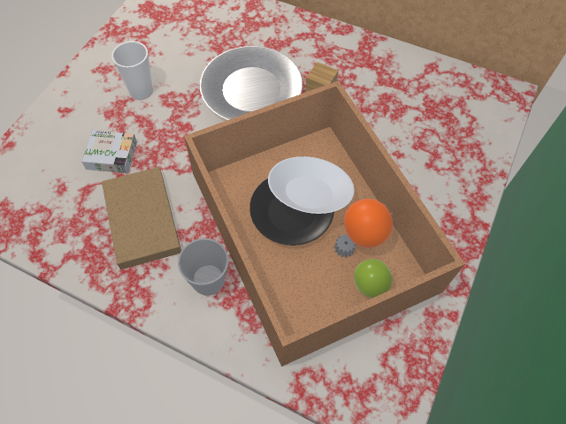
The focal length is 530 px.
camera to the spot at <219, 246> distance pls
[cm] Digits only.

86

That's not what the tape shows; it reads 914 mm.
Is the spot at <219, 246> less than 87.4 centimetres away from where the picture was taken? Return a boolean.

false

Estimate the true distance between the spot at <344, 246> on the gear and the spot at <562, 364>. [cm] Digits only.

40.9

